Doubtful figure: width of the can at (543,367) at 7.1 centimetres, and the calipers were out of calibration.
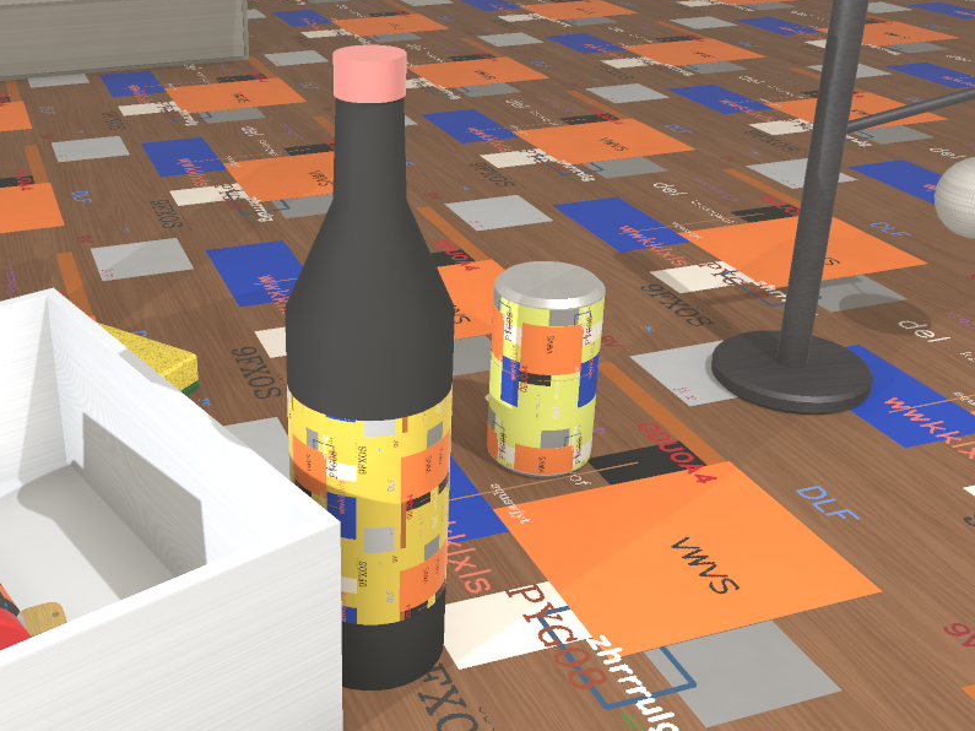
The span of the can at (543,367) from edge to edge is 6.4 centimetres.
